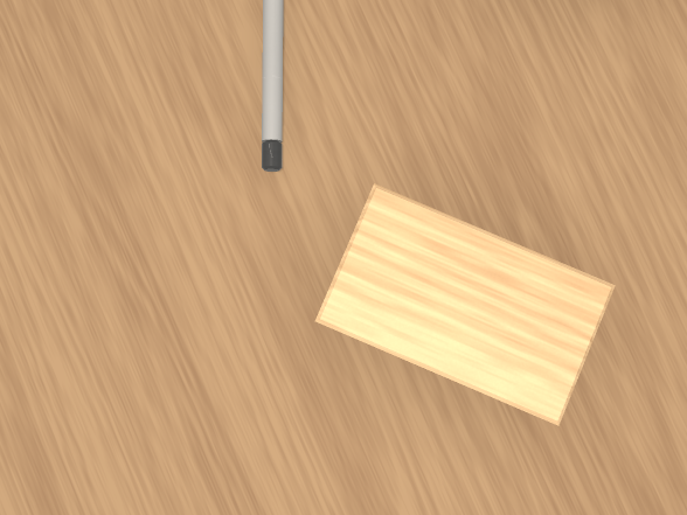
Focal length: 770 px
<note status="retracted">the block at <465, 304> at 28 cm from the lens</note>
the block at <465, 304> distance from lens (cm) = 26.5
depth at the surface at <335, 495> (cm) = 29.3
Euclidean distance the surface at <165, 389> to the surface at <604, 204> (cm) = 18.6
